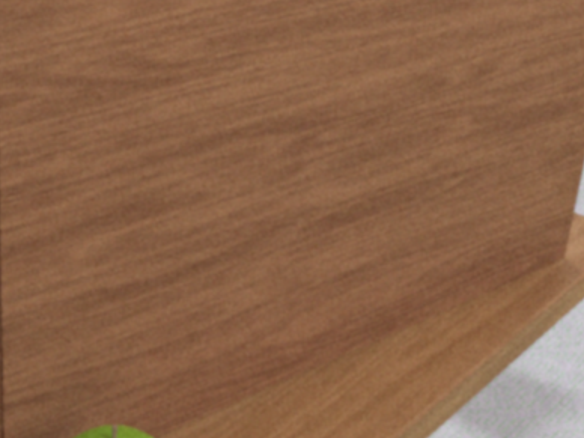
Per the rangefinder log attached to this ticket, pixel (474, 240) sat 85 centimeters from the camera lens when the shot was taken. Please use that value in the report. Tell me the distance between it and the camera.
Along the camera's viewing axis, pixel (474, 240) is 85 centimeters out.
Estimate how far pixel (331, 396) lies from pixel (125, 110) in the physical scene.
The direct distance between pixel (125, 110) and pixel (331, 396) works out to 26.2 centimeters.
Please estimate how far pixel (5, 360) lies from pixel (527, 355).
Measured in 3D, the distance from pixel (5, 360) to pixel (527, 355) is 153 centimeters.
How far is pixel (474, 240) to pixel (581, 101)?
Measured point to point, pixel (474, 240) and pixel (581, 101) are 12.8 centimeters apart.
